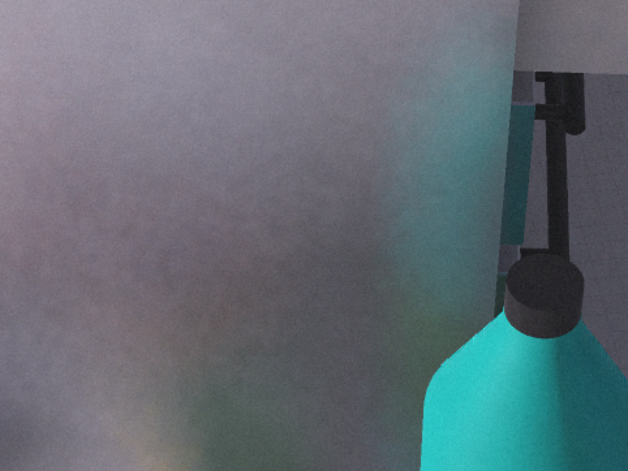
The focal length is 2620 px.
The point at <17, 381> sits 1.189 meters from the camera.
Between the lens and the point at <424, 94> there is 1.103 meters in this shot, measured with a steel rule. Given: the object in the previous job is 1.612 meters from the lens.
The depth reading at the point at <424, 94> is 1.103 meters.
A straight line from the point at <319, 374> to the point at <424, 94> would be 0.189 meters long.
